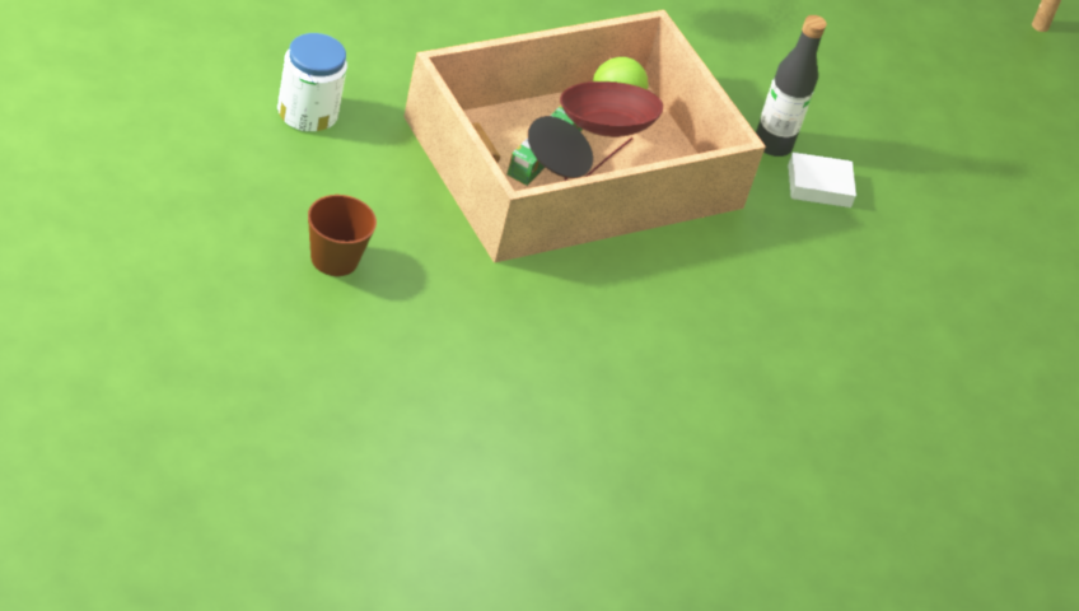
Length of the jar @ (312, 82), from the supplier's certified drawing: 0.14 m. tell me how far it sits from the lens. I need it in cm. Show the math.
Physical span ≈ 14.0 cm (your figure)
Opposite edges: (305, 130), (320, 34)
Apparent span = √((320 - 305)² + (130 - 34)²) = 97 px
Focal length ≈ 2460 px
Depth = focal length × physical span / apparent span = 2460 × 14.0 / 97 = 355.1 cm
